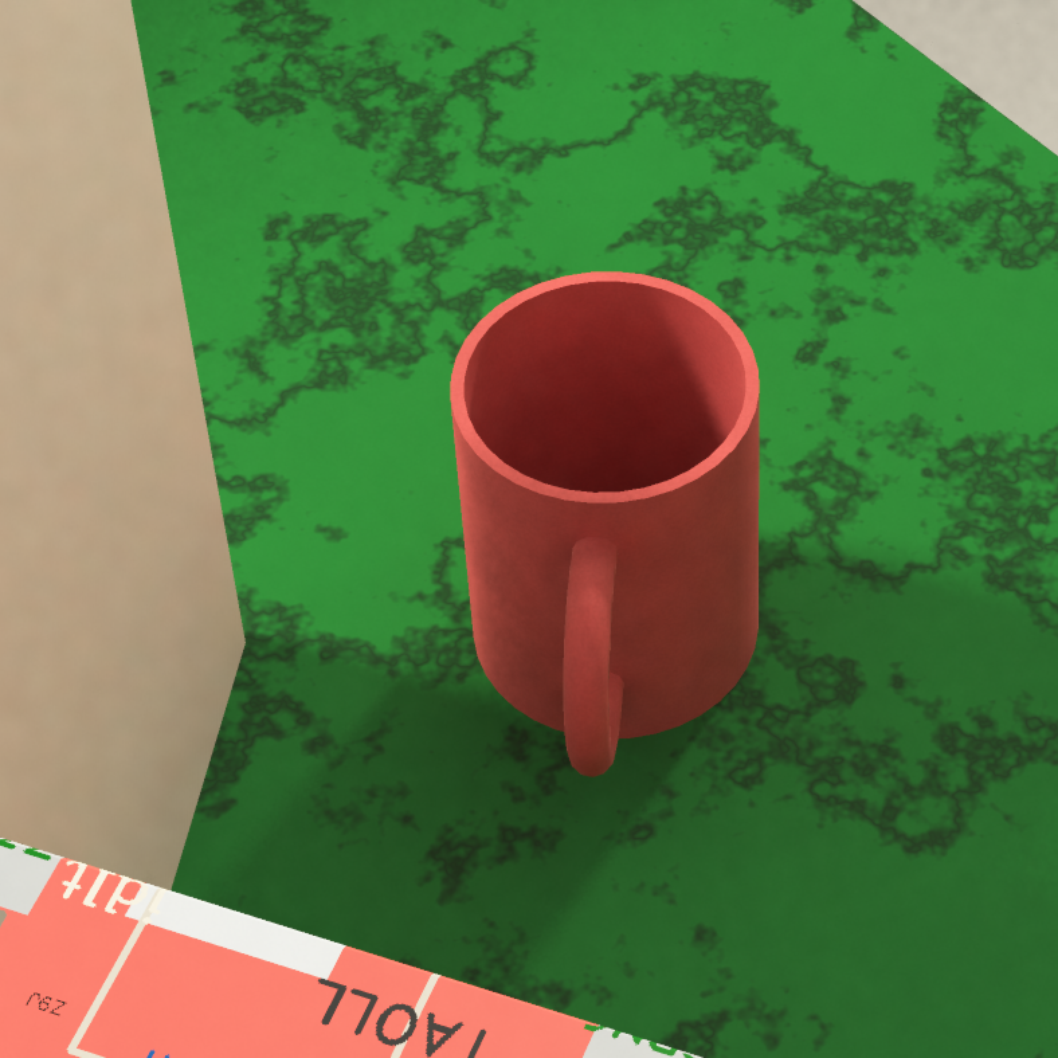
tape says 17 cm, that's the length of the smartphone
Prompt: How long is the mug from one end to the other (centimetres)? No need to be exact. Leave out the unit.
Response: 11

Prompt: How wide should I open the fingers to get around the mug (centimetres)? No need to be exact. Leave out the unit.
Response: 7

